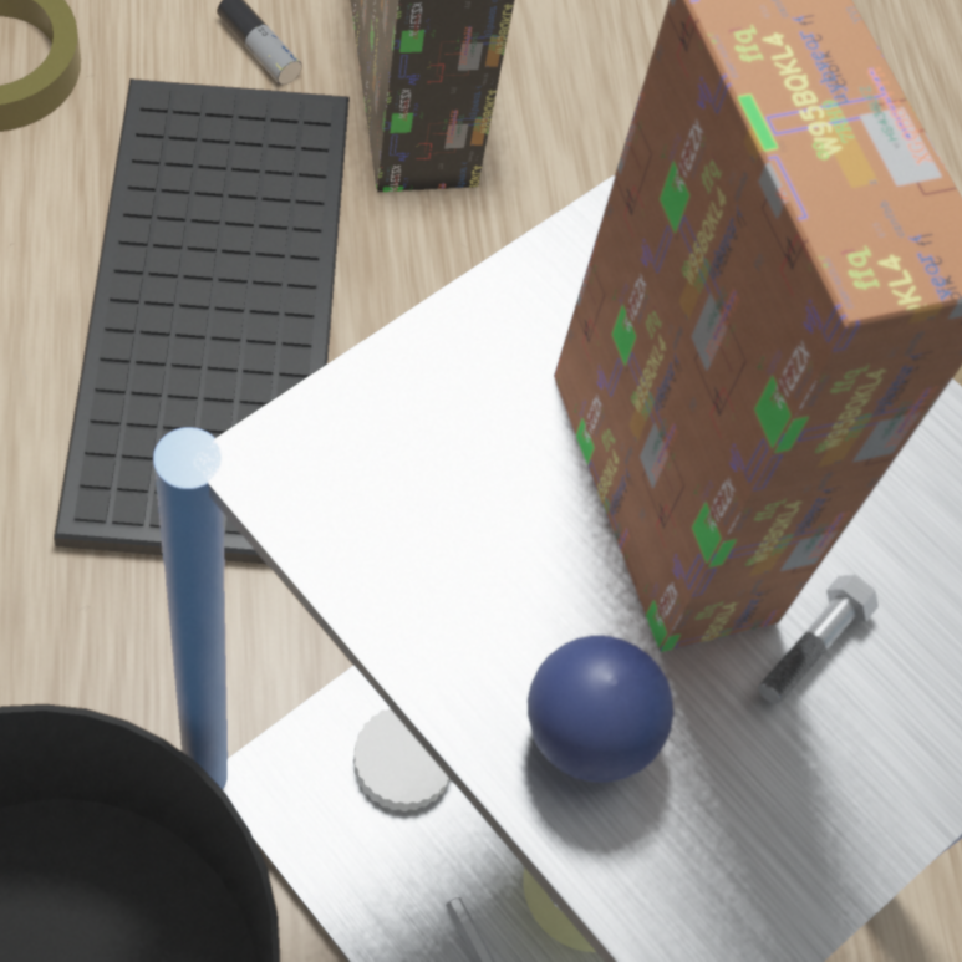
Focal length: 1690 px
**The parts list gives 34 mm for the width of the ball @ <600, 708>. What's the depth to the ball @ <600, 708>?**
That's 392 mm.

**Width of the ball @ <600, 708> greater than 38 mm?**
No

